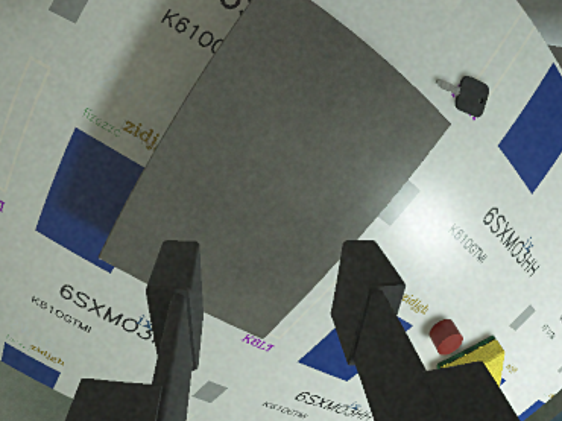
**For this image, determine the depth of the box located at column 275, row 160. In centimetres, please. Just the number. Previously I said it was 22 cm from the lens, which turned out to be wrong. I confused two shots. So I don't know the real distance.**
18.1

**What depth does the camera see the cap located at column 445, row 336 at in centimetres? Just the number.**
28.6

